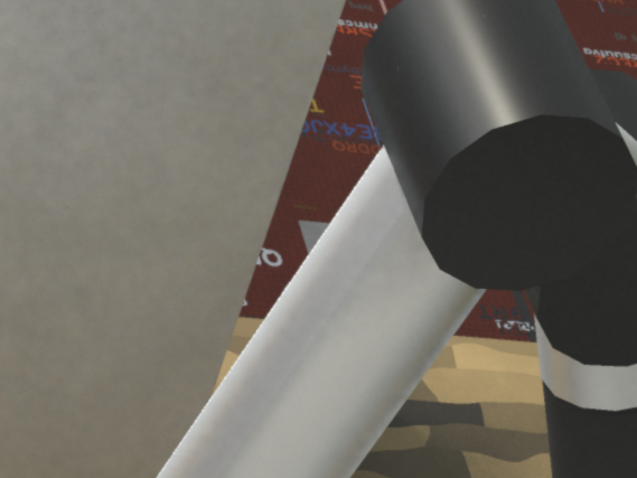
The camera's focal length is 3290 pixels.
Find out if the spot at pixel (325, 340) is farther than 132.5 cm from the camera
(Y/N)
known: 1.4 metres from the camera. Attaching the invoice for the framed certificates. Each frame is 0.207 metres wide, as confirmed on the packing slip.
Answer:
Y.
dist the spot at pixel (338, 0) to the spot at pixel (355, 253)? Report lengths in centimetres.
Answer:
Roughly 32.9 cm.
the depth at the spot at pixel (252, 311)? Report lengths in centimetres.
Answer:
Roughly 402 cm.
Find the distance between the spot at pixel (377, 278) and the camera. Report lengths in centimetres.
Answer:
Roughly 138.1 cm.
